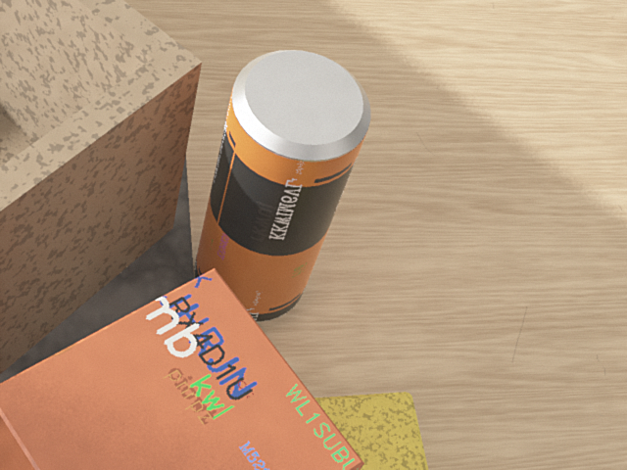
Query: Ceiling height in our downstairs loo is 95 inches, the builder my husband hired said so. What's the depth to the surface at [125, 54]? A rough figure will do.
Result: About 16 inches
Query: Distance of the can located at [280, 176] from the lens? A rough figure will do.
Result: About 15 inches
